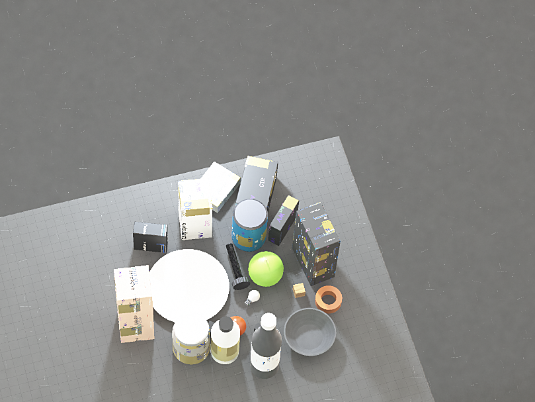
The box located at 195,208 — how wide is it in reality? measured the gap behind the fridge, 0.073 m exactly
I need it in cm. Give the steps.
Distance ≈ 367.1 cm
Edge pixels: (179, 210), (212, 207)
Span in pixels = sqrt((212 - 179)^2 + (210 - 207)^2) = 33 px
Focal length ≈ 1760 px
Real span = distance * span in pixels / focal length = 367.1 * 33 / 1760 = 6.9 cm
